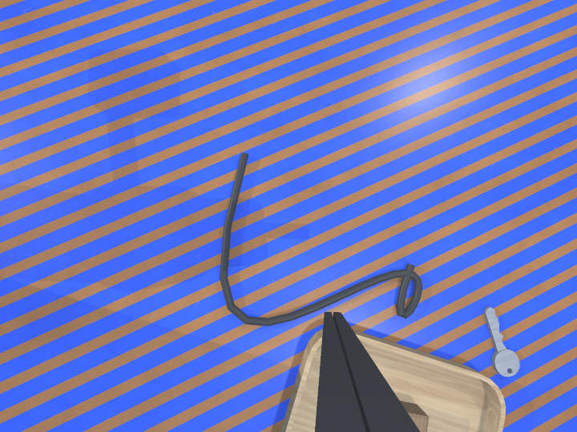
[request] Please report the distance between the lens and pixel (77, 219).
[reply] Maybe 0.229 m.
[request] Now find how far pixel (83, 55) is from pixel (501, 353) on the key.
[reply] The distance is about 0.402 m.
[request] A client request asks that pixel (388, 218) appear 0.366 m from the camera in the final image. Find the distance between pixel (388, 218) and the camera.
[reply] Around 0.244 m.
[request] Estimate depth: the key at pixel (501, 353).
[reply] Around 0.234 m.
